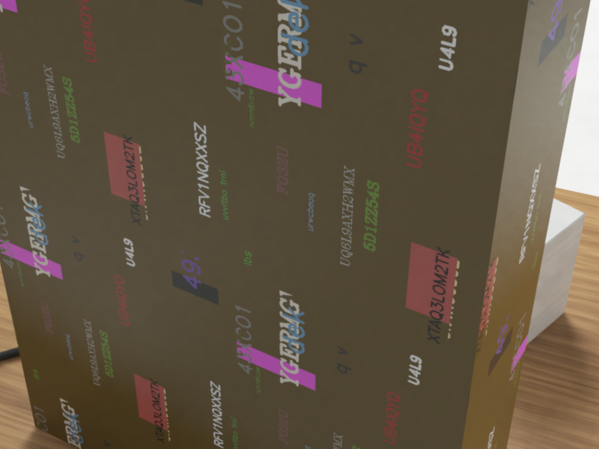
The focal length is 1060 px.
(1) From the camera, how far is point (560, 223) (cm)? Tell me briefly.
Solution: 52.9 cm or so.
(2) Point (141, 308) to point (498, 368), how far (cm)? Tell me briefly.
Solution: Around 13.9 cm, point to point.
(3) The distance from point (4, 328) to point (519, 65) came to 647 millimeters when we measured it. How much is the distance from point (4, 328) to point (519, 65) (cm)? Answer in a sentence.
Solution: It comes to 64.7 cm.
